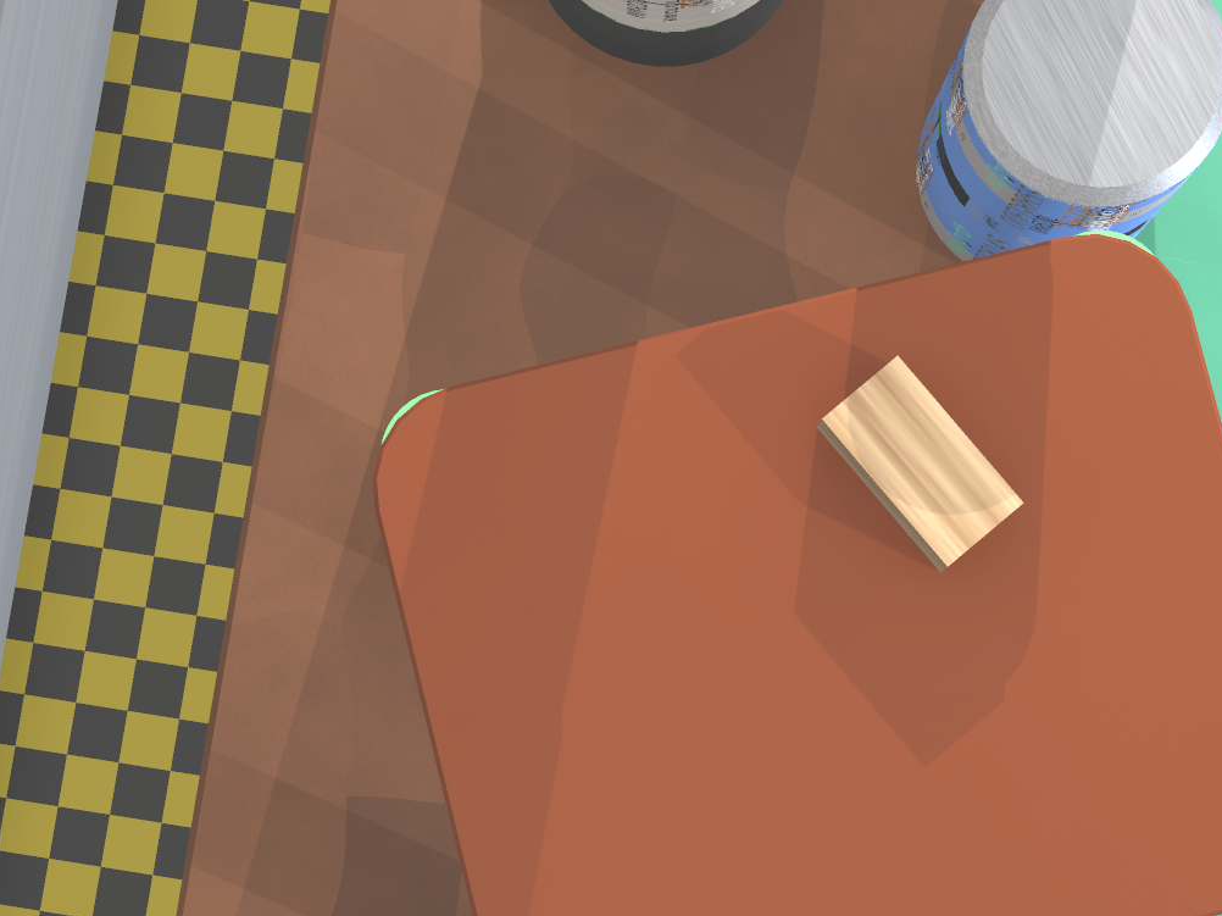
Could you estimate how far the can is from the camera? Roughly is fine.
about 84 centimeters

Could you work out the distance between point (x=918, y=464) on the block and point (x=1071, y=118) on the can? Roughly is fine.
about 15 centimeters

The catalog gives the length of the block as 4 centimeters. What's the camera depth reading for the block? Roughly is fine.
about 72 centimeters

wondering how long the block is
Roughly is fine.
4 centimeters

